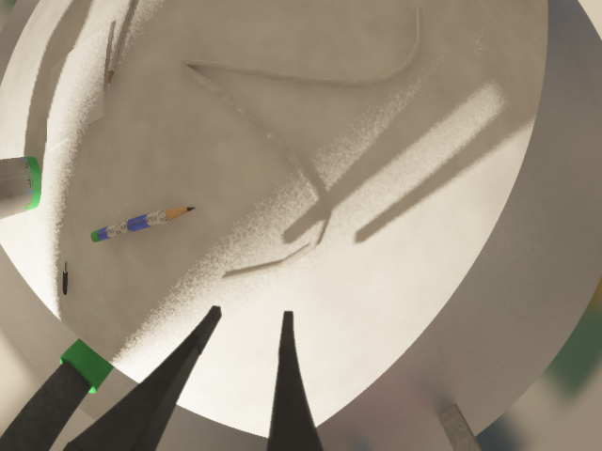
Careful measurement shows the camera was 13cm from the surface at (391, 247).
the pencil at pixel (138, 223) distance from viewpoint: 11.6cm.
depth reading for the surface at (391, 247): 13cm.
